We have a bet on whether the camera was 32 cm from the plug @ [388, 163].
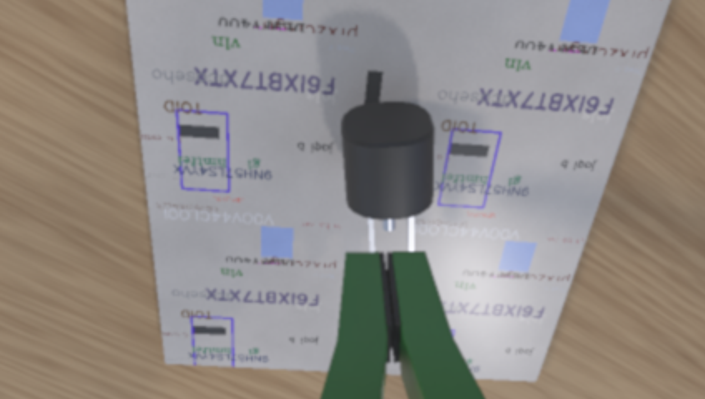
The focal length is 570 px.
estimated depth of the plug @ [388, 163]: 16 cm
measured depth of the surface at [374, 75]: 18 cm
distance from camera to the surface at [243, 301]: 23 cm
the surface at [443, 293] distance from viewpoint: 23 cm
